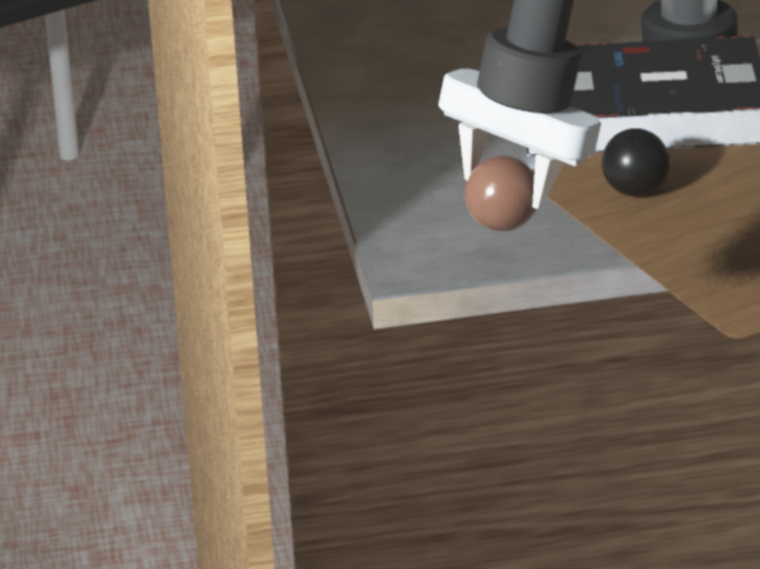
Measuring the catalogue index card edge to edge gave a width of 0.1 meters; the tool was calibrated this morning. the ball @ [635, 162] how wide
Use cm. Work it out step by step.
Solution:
Distance ≈ 267.8 cm
Edges: (602, 162), (669, 162)
Apparent span = 669 - 602 = 67 px
Focal length ≈ 3270 px
Actual span = distance · apparent span / focal length = 267.8 · 67 / 3270 = 5.5 cm
